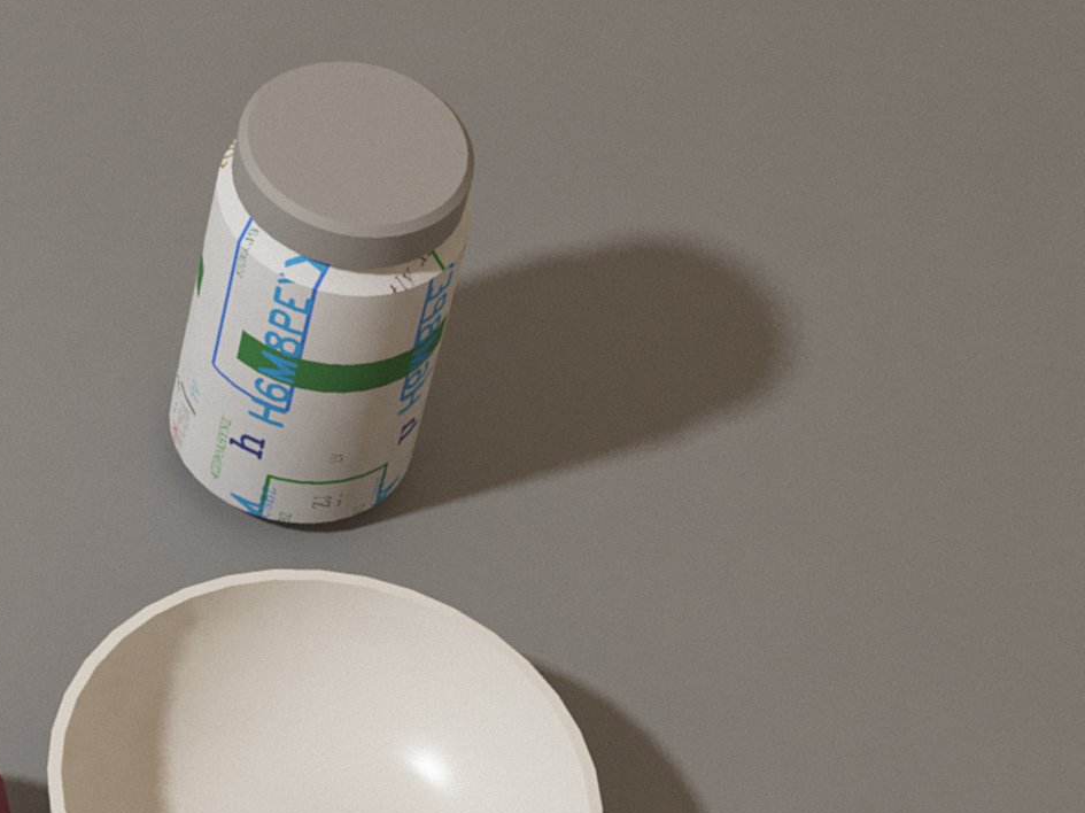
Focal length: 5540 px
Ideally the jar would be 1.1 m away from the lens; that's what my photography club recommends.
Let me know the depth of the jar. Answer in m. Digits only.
1.3
